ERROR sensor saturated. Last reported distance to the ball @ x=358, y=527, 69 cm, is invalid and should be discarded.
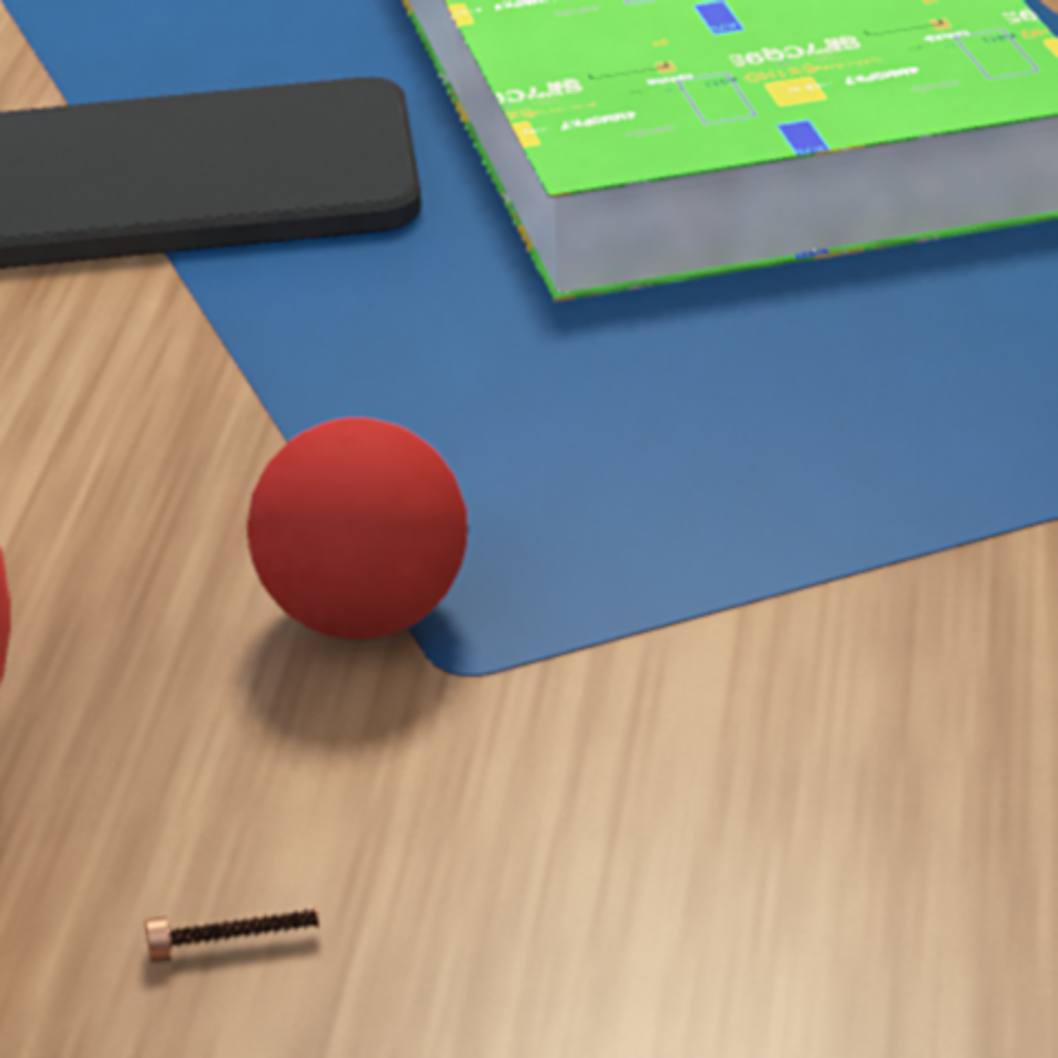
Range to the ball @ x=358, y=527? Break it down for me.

Real size ~ 4.2 cm
Opposite edges: (247, 527), (466, 527)
Size in the image = 466 - 247 = 219 px
Focal length ~ 3200 px
Depth = focal length * real size / size in the image = 3200 * 4.2 / 219 = 61.4 cm
